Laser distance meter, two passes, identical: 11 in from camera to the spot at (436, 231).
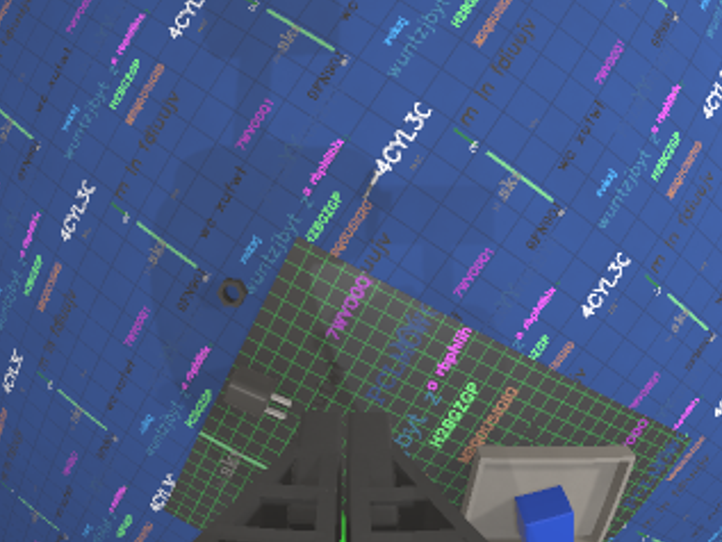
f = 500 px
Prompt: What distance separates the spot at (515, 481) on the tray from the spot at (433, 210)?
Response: roughly 7.6 in

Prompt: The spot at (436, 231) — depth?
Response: 11 in

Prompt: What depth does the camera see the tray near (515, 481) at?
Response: roughly 12.1 in

